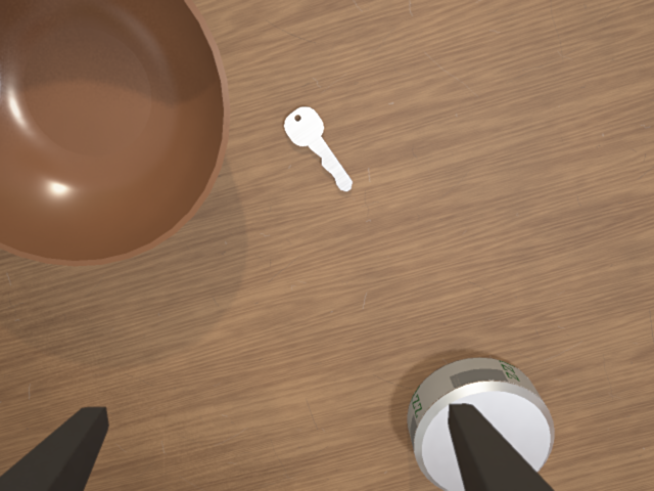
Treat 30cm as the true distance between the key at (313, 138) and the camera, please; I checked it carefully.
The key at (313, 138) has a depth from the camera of 30cm.
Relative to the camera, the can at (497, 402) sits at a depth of 32.3cm.
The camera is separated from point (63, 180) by 29.7cm.
